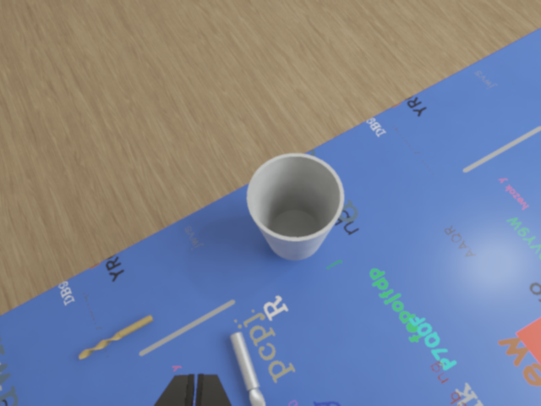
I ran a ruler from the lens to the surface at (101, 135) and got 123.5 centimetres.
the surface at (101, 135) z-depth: 123.5 centimetres
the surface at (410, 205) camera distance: 42.9 centimetres
